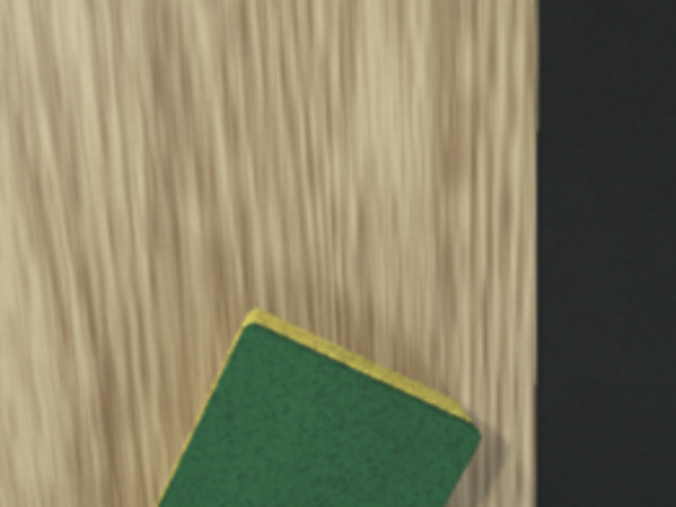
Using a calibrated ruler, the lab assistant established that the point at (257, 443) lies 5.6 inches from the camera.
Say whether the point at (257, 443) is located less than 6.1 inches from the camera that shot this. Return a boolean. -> true
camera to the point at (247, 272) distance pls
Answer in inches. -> about 6.2 inches
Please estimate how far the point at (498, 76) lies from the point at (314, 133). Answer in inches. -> about 1.7 inches
